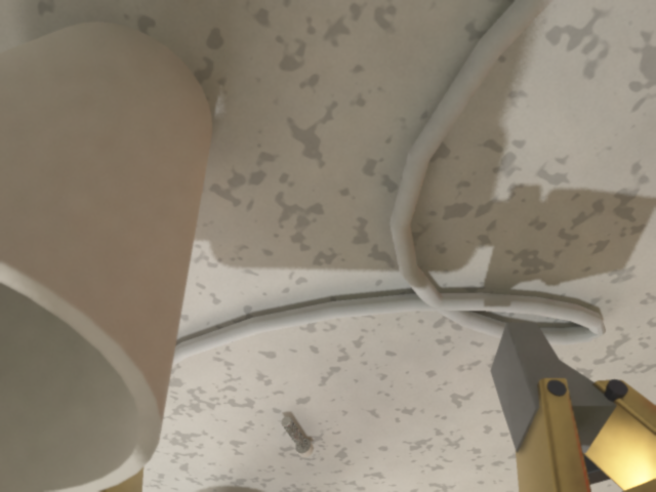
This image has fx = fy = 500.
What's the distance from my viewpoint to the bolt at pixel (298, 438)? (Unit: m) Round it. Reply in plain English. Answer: Around 0.23 metres.
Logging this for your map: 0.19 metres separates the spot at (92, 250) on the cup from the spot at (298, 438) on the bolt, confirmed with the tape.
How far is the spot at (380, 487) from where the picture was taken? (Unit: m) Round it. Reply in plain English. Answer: It's 0.27 metres away.
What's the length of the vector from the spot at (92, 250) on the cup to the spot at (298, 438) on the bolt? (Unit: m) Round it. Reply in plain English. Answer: The answer is 0.19 metres.
